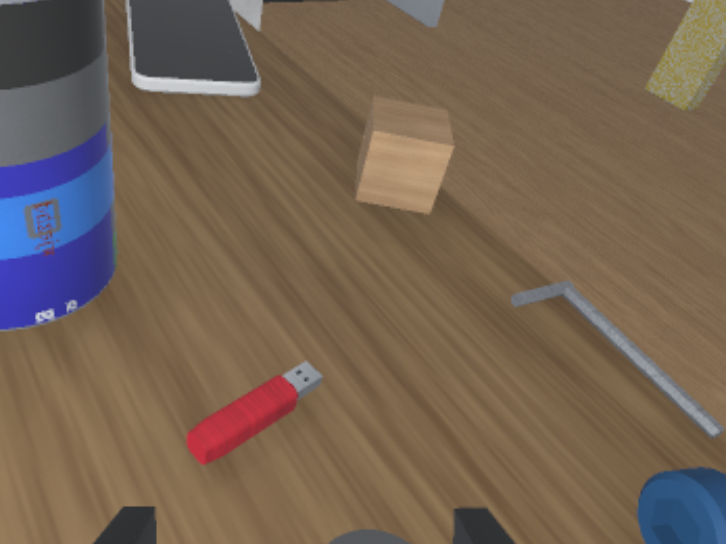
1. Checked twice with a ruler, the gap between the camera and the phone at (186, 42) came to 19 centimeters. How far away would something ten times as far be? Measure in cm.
190
